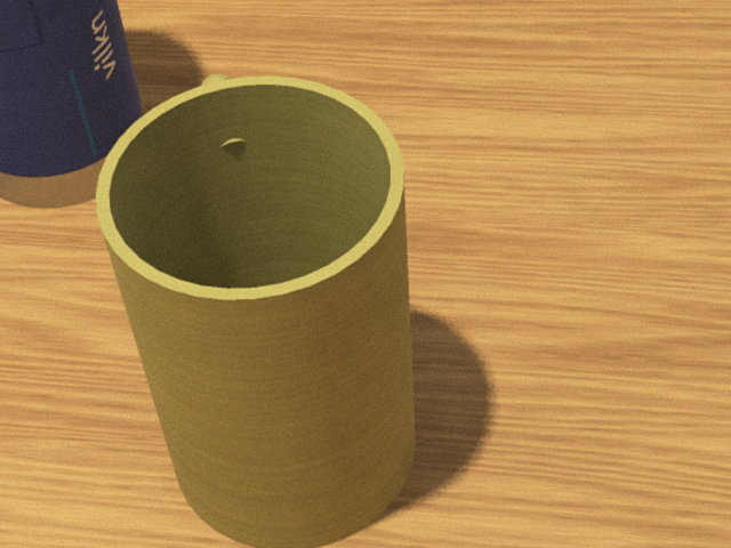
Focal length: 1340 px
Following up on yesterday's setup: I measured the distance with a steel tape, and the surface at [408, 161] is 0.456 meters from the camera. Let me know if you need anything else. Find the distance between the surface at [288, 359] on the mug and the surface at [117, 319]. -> 0.135 meters
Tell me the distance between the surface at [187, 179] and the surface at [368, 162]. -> I get 0.048 meters.
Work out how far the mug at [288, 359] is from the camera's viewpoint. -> That's 0.298 meters.
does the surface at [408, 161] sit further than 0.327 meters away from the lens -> yes
